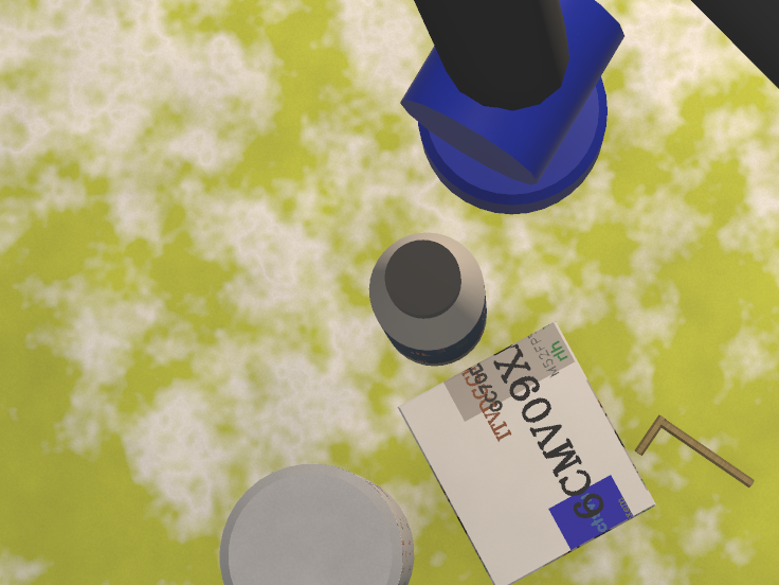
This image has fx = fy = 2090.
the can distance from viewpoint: 33.1 inches
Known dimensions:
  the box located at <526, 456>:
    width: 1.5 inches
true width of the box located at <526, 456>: 1.5 inches
